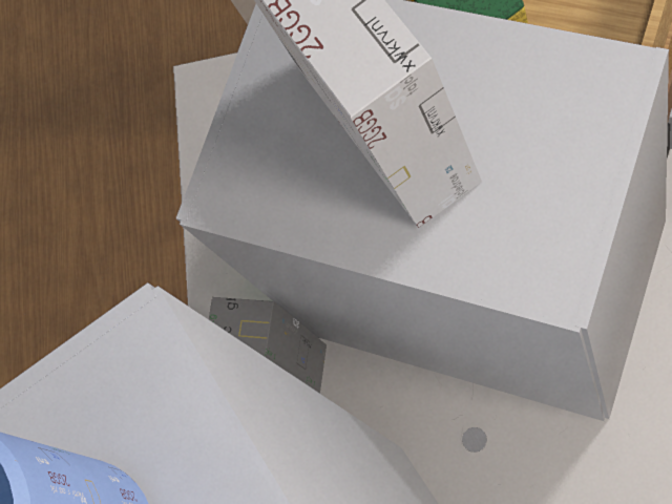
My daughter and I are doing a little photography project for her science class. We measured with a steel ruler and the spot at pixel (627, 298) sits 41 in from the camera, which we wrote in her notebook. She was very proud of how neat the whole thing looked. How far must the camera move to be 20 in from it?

21 in

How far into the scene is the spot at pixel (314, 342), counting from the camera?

about 48.6 in

